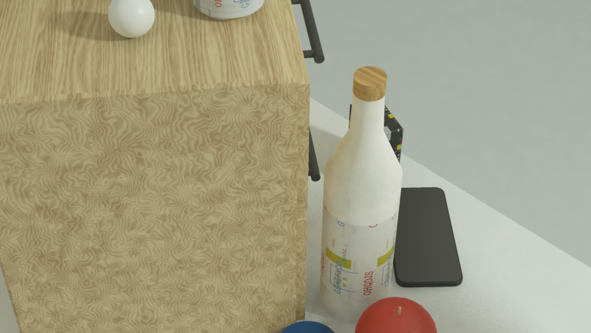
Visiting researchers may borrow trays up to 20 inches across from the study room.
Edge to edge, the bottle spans 3 inches.
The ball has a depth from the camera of 32 inches.
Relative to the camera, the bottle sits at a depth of 36 inches.
